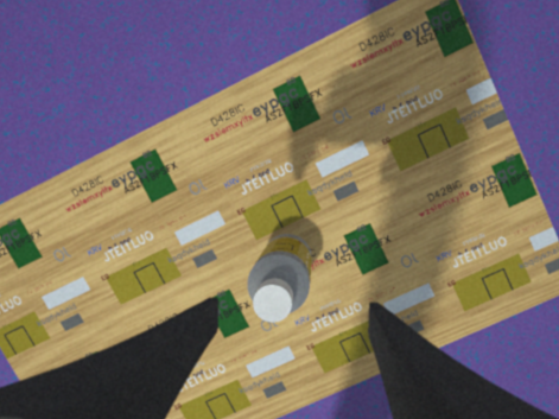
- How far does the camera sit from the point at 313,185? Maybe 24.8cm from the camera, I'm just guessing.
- 32.7cm.
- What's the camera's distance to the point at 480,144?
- 29.4cm.
